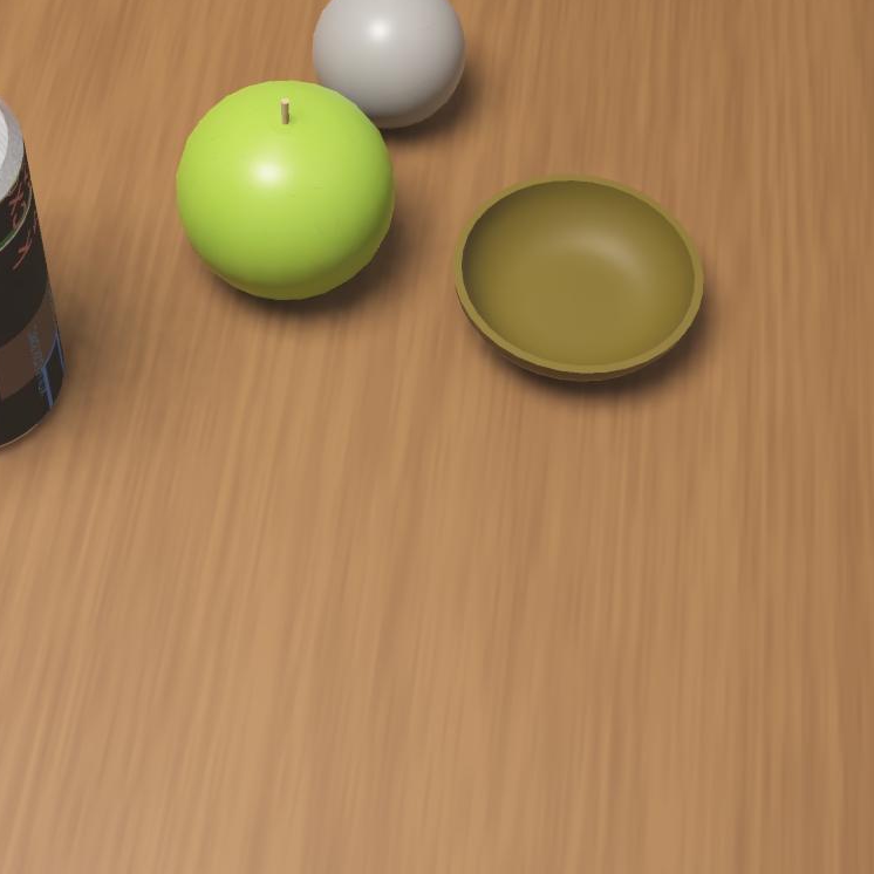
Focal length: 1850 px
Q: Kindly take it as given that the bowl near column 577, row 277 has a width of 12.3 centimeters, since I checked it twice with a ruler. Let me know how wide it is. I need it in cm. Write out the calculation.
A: Physical size ≈ 12.3 cm (your figure)
Answer: 12.3 cm
